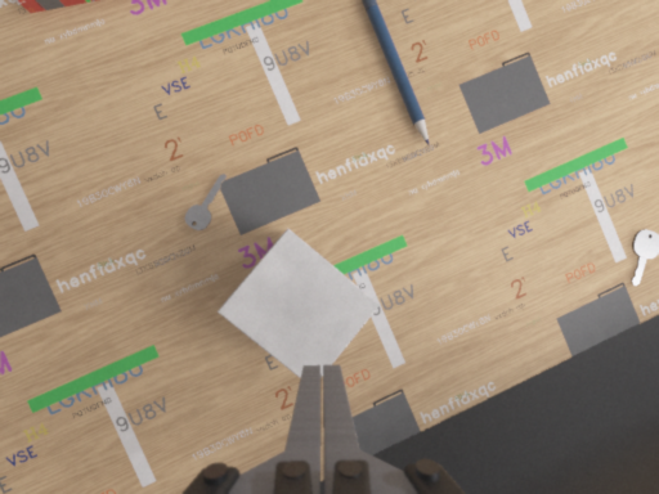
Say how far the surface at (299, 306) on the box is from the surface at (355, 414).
Approx. 14.4 cm.

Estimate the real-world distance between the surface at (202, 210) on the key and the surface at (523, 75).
Approx. 31.1 cm.

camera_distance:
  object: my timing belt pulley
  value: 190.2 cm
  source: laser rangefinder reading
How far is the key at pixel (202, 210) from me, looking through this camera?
Approx. 31.1 cm.

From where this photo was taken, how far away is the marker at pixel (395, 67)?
Approx. 32 cm.

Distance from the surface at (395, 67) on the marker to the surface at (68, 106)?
Approx. 27.3 cm.

